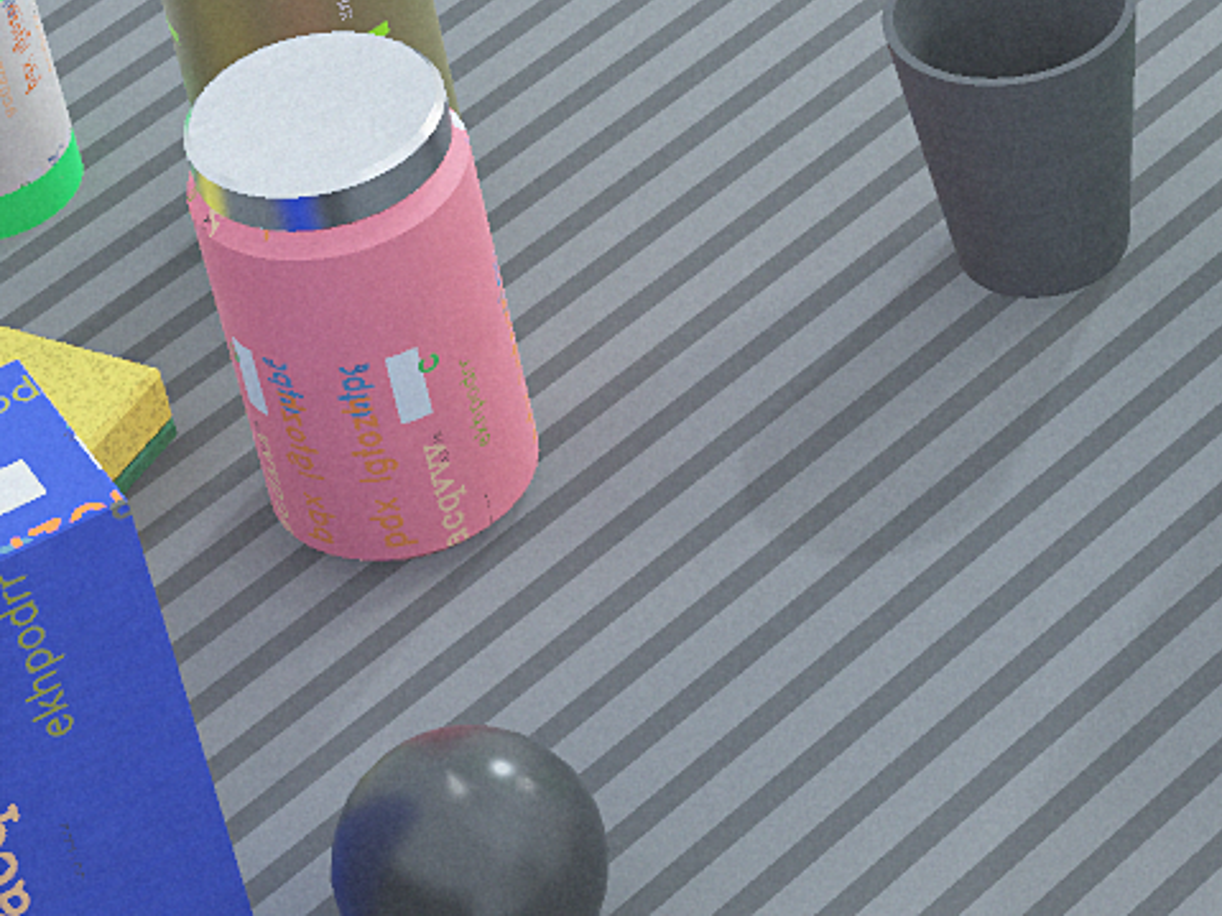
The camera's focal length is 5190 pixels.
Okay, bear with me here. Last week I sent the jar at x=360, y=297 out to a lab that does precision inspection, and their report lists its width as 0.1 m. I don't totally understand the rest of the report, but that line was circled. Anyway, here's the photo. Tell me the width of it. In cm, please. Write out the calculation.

Physical size = 10.0 cm (from the question)
Answer: 10.0 cm
